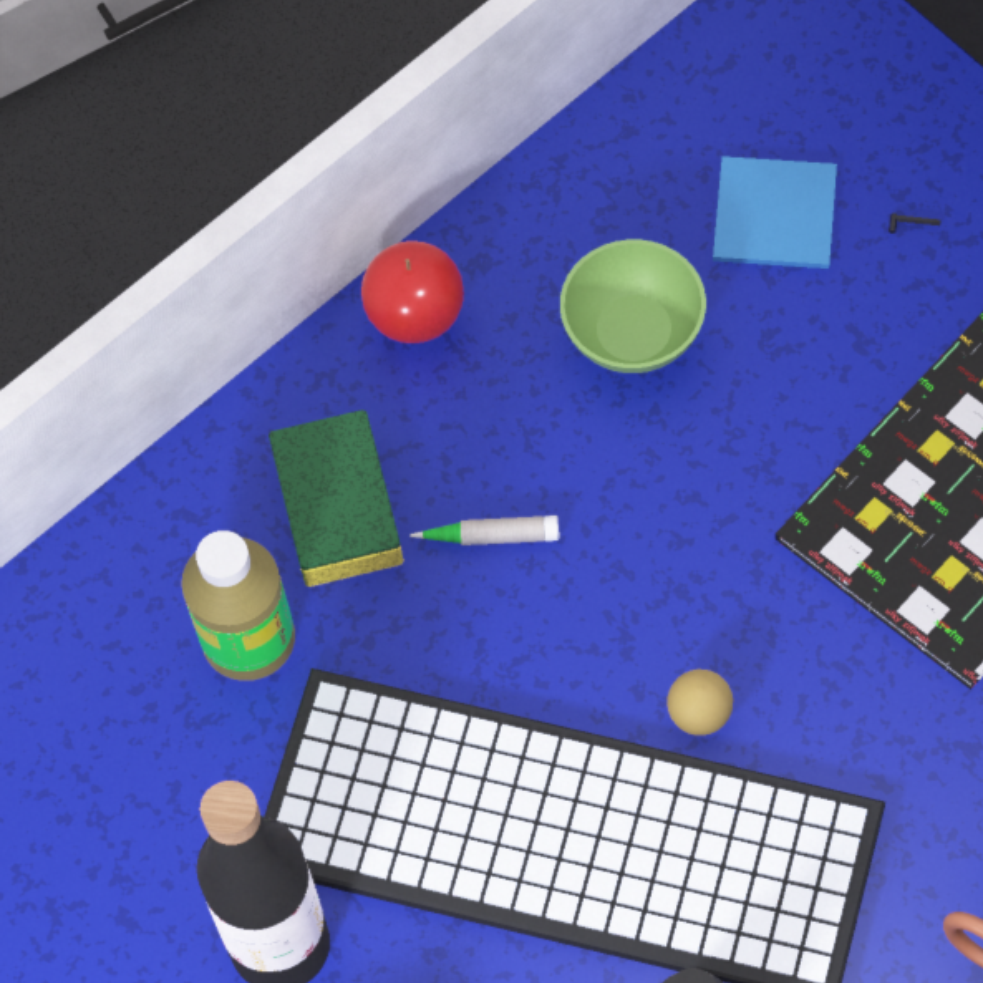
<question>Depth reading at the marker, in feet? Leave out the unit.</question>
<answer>6.8</answer>
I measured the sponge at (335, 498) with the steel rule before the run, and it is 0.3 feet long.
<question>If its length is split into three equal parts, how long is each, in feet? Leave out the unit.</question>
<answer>0.1</answer>
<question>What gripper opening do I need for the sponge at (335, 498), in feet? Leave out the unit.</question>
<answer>0.2</answer>
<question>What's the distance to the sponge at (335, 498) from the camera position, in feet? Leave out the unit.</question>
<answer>6.2</answer>
